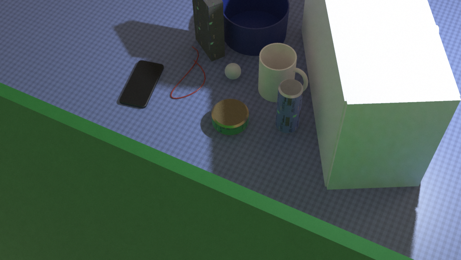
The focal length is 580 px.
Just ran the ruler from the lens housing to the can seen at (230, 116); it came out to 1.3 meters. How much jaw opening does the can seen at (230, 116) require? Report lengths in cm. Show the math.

Distance from the camera = 130.0 cm (your figure)
Endpoints: (211, 116), (248, 116)
Apparent size = 248 - 211 = 37 px
Actual size = distance from the camera × apparent size / focal length = 130.0 × 37 / 580 = 8.3 cm
